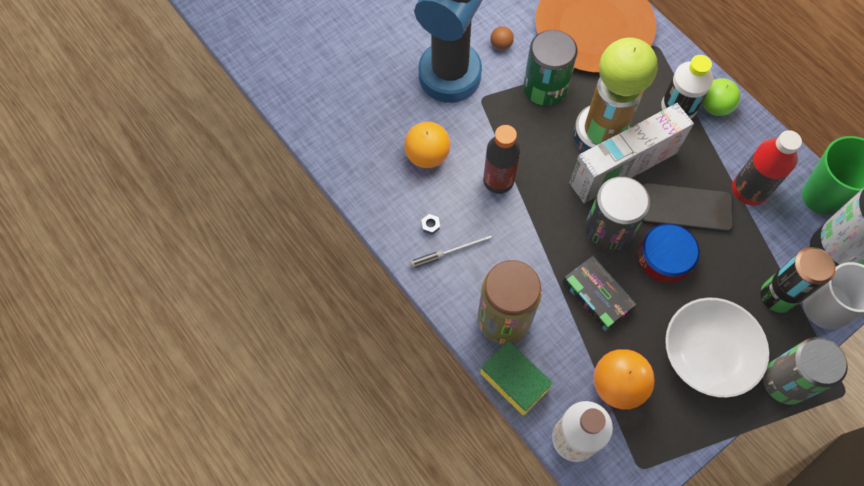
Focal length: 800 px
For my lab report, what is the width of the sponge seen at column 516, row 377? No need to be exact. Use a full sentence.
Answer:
Width-wise, the sponge seen at column 516, row 377 comes in at 0.09 m.
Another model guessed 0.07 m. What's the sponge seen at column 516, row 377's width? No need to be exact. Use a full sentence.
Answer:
Edge to edge, the sponge seen at column 516, row 377 spans 0.09 m.
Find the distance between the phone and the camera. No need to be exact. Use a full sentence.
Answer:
Measured from the camera, the phone is 1.24 m away.
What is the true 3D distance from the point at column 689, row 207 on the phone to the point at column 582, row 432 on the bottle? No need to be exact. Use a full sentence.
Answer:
The vector from the point at column 689, row 207 on the phone to the point at column 582, row 432 on the bottle has a length of 0.43 m.
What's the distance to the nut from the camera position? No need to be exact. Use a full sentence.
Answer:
The camera sees the nut at a depth of 1.22 m.
